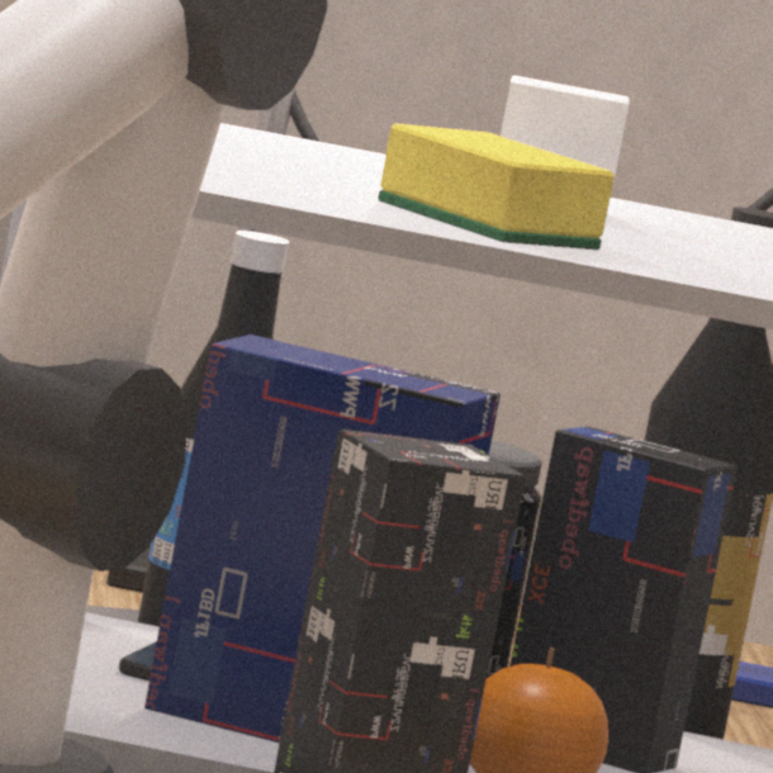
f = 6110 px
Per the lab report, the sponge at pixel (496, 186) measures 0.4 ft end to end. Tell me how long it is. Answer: 0.4 ft
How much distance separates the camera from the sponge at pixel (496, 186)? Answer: ~10.2 ft
